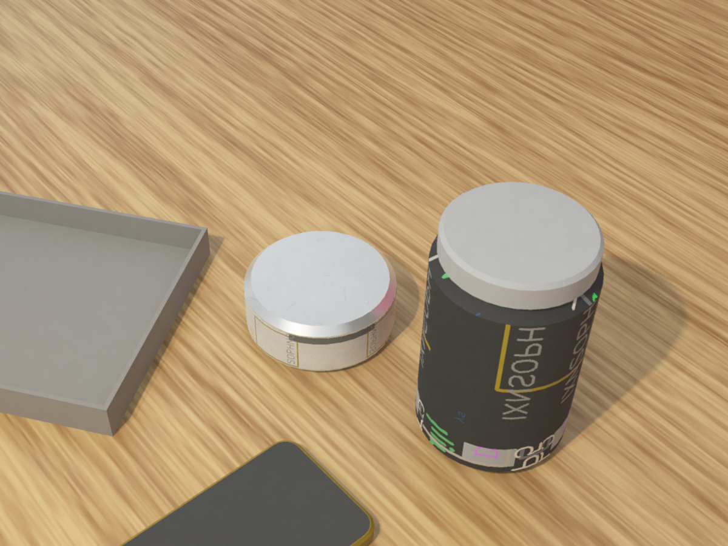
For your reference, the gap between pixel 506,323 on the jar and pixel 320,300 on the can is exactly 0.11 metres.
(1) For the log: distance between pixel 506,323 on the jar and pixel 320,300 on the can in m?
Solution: Straight line: 0.11 metres.
